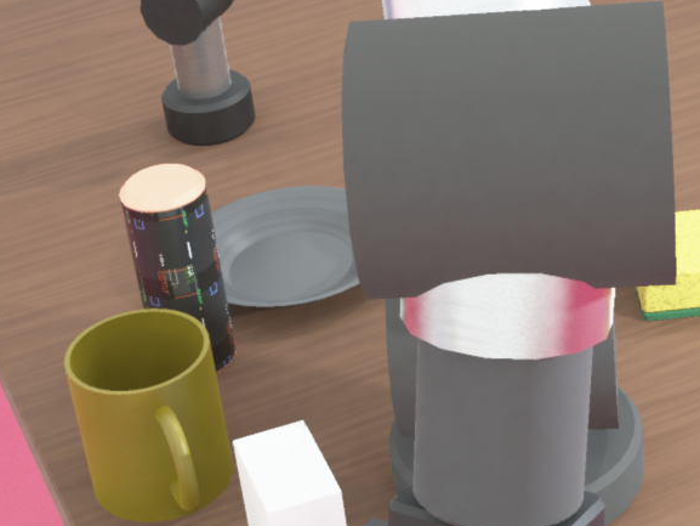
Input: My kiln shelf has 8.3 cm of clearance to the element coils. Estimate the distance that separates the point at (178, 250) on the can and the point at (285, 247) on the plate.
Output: Straight-line distance, the point at (178, 250) on the can to the point at (285, 247) on the plate: 18.1 cm.
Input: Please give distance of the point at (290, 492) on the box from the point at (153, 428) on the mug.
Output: The vector from the point at (290, 492) on the box to the point at (153, 428) on the mug has a length of 11.6 cm.
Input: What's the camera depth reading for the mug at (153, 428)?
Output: Relative to the camera, the mug at (153, 428) sits at a depth of 112 cm.
